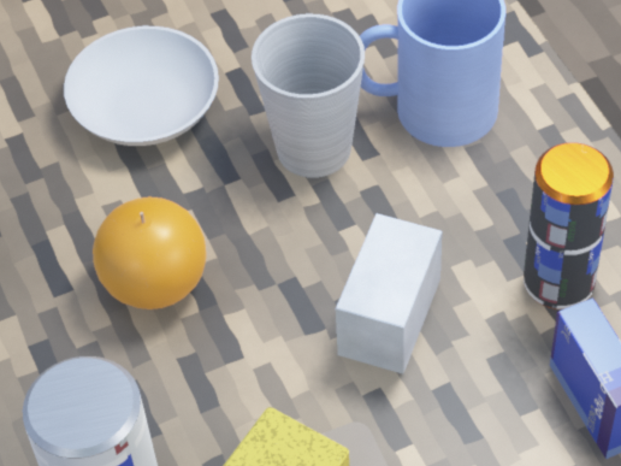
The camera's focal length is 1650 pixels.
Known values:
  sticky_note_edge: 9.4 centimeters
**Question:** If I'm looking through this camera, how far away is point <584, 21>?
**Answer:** 262 centimeters

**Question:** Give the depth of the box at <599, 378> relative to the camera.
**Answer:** 107.9 centimeters

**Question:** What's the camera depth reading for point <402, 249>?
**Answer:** 115.9 centimeters

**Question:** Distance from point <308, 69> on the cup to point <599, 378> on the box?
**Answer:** 35 centimeters

